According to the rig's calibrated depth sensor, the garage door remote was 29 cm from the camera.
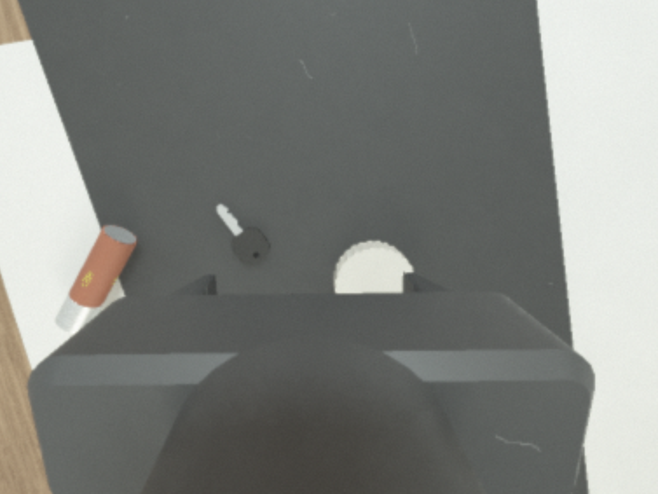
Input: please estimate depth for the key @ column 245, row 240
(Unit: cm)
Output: About 22.8 centimeters.
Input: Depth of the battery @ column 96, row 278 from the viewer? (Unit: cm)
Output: Roughly 21.4 centimeters.
